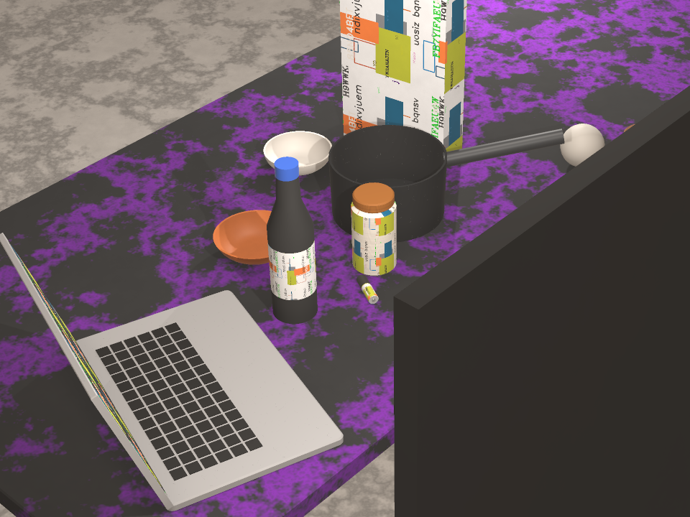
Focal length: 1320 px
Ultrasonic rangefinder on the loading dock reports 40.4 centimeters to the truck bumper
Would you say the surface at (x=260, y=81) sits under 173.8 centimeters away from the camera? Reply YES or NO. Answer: NO.
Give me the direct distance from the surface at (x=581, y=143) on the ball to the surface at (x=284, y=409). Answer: ~68 centimeters.
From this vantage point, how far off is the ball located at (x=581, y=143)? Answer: ~198.2 centimeters.
